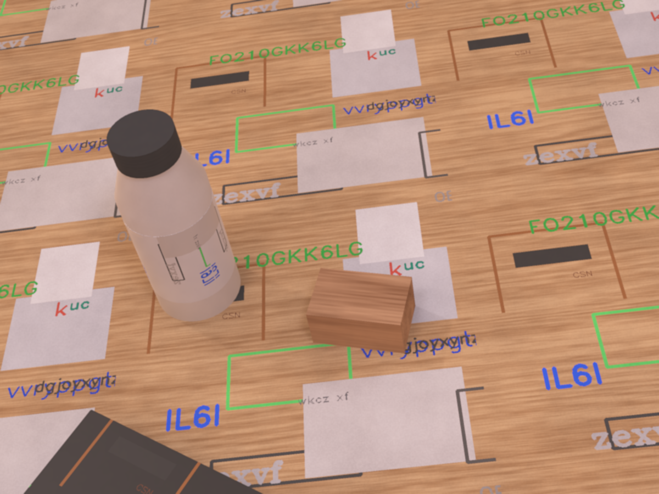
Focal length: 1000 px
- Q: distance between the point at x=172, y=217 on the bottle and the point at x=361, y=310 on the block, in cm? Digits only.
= 9.6
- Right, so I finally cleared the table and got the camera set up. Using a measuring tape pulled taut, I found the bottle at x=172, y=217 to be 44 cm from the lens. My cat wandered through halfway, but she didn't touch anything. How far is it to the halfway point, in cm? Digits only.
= 22
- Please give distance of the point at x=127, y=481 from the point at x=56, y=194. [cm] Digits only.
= 21.3
